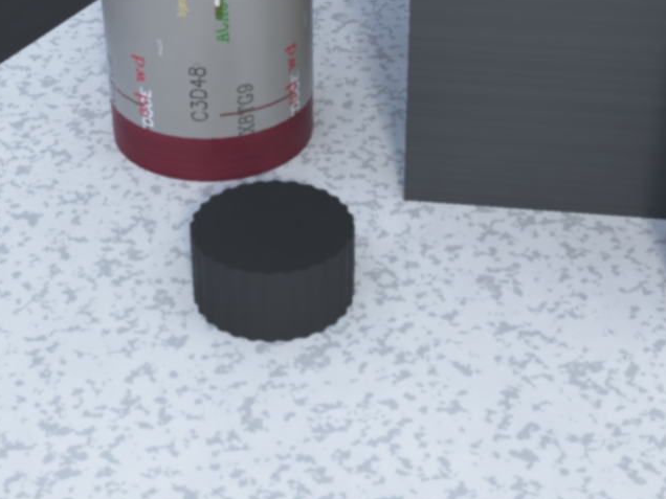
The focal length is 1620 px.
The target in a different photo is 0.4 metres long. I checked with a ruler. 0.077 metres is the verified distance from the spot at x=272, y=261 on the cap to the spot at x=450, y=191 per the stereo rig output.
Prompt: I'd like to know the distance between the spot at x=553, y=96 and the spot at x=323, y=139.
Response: 0.082 metres

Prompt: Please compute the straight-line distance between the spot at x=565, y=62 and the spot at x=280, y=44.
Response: 0.081 metres

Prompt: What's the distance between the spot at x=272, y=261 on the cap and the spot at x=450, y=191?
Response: 0.077 metres

